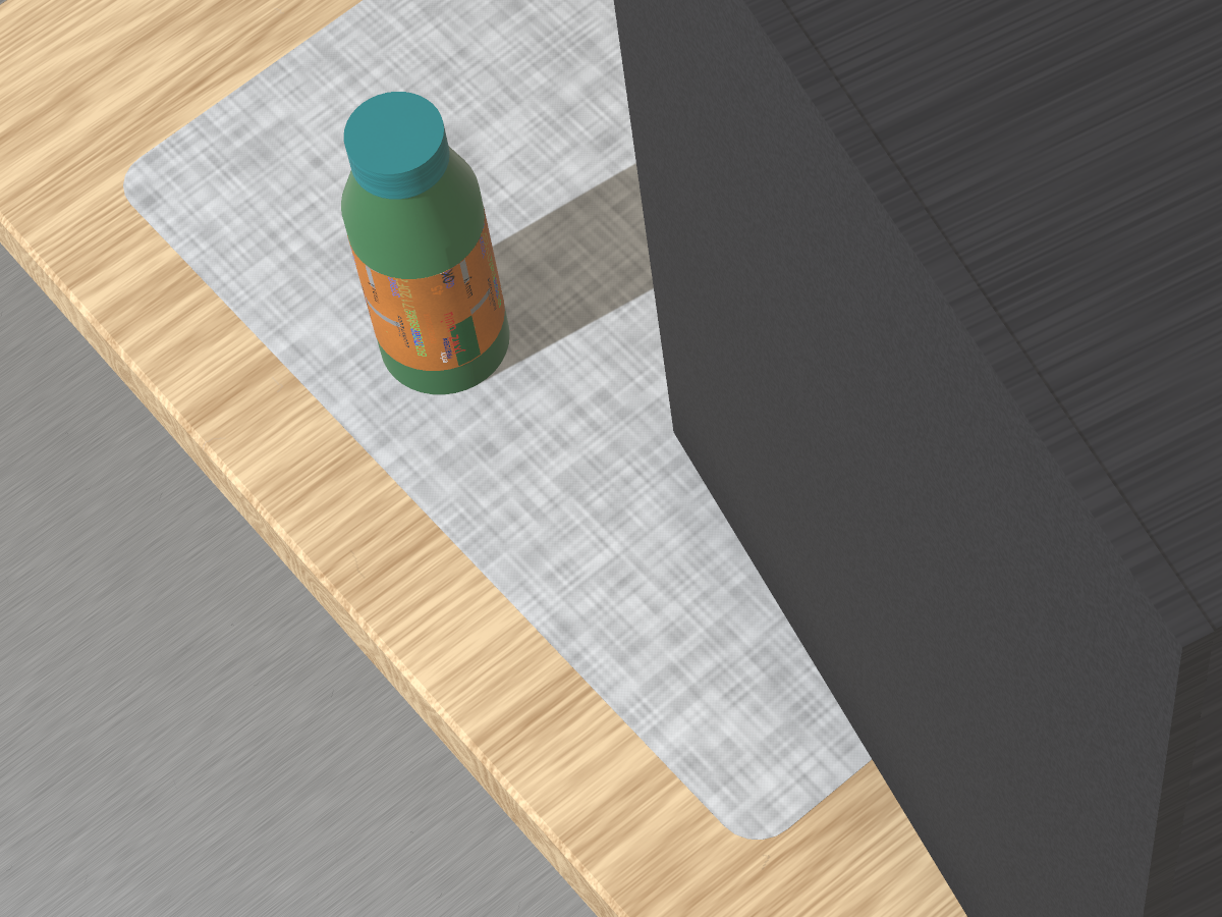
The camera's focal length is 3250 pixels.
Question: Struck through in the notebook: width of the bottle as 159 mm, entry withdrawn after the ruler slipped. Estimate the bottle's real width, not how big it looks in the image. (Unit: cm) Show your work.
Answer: Depth ≈ 99.3 cm
Endpoints: (355, 259), (487, 226)
Span in the image = √((487 - 355)² + (259 - 226)²) = 136 px
Actual span = depth · span in the image / focal length = 99.3 · 136 / 3250 = 4.2 cm
